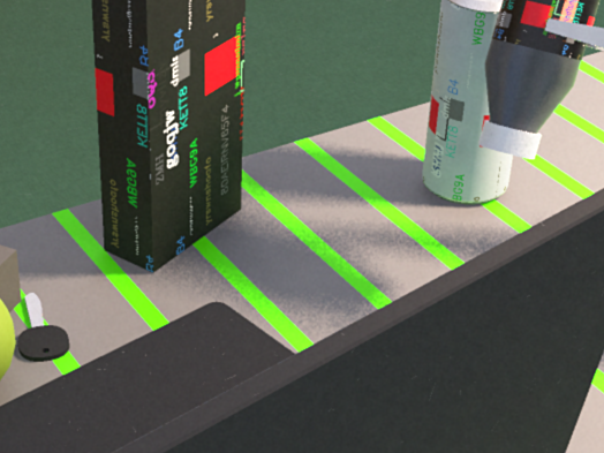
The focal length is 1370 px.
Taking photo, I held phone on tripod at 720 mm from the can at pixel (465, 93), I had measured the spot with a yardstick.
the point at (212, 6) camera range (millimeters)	656
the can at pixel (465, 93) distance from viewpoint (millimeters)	720
